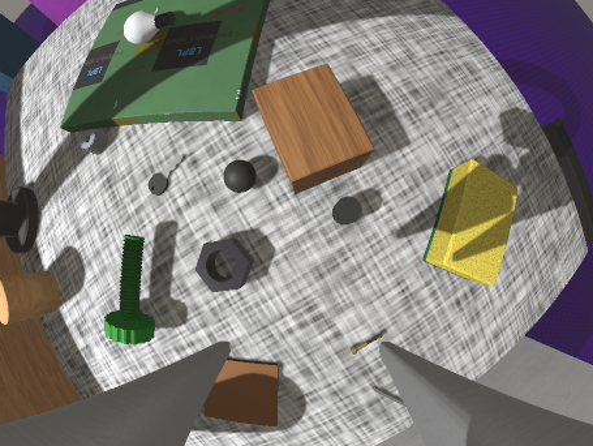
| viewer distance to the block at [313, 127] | 16.5 cm. |
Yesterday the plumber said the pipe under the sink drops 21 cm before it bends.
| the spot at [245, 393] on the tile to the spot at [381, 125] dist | 26.9 cm. |
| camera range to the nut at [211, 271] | 20 cm. |
